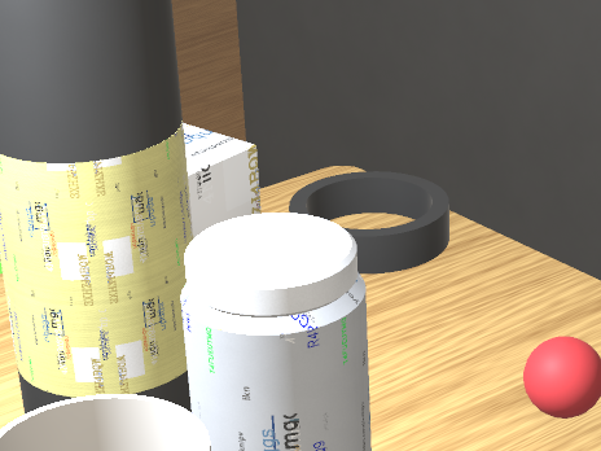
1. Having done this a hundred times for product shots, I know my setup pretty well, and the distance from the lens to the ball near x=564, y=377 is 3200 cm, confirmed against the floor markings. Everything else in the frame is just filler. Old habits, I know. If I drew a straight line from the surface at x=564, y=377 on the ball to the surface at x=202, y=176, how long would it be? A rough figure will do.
26 cm.
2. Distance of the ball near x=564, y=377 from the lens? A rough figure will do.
3200 cm can't be right. It looks like about 74 cm.
